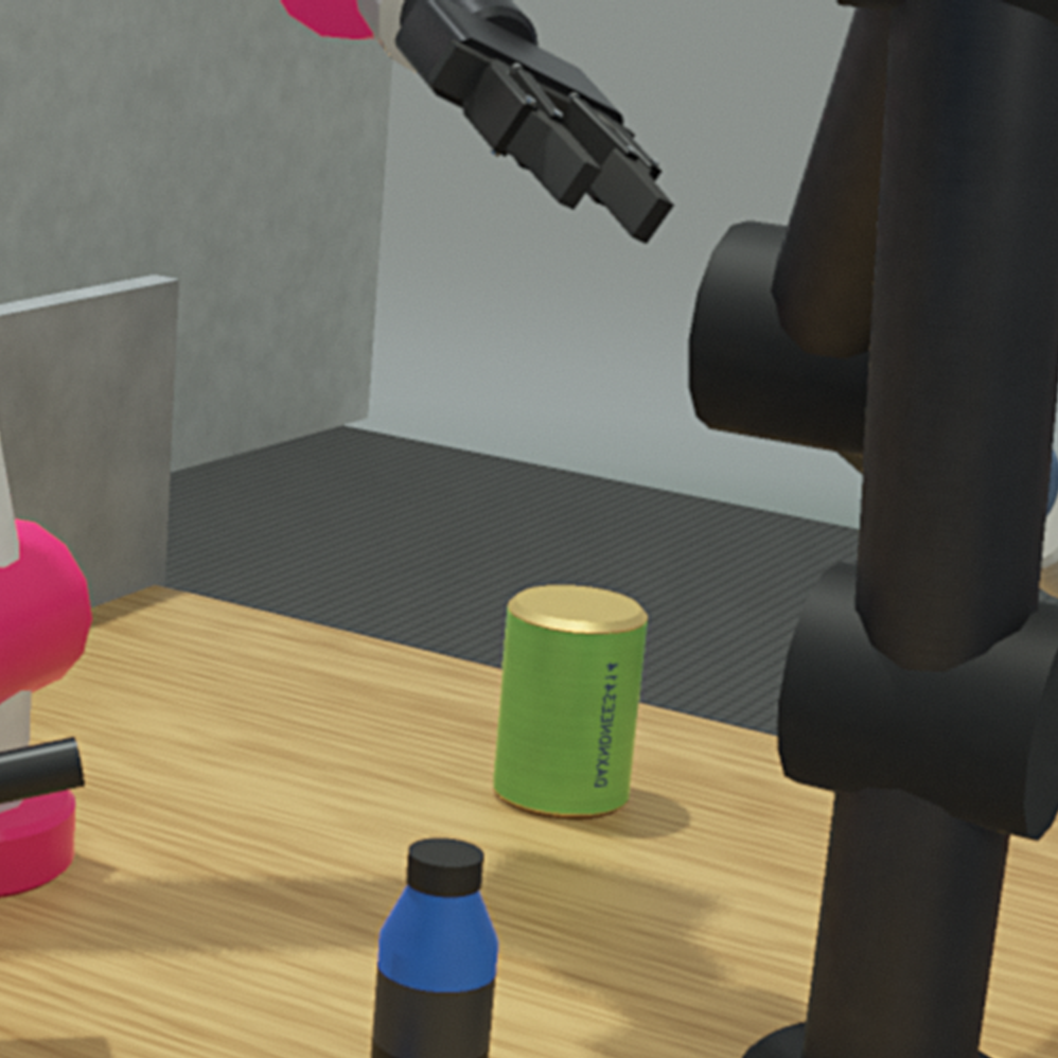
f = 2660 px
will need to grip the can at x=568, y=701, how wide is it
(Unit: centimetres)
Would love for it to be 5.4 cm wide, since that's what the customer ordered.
7.3 cm
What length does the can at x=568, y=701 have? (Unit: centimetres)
12.4 cm
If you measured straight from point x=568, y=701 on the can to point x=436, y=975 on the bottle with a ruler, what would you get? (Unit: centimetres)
38.1 cm
